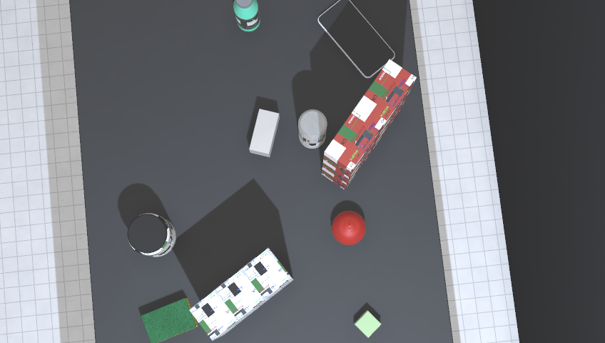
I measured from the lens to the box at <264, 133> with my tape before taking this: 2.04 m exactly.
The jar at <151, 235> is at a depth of 1.93 m.
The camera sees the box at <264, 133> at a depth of 2.04 m.
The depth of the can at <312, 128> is 1.94 m.
